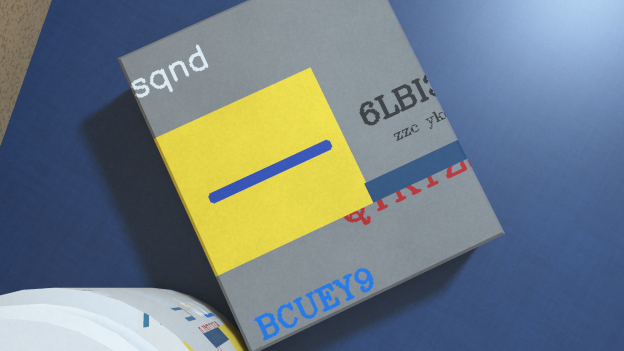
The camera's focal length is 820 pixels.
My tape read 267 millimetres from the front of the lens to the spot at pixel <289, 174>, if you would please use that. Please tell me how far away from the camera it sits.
That's 267 millimetres.
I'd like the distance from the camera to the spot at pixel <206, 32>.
273 millimetres from the camera.
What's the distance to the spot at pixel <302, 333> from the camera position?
The depth is 294 millimetres.
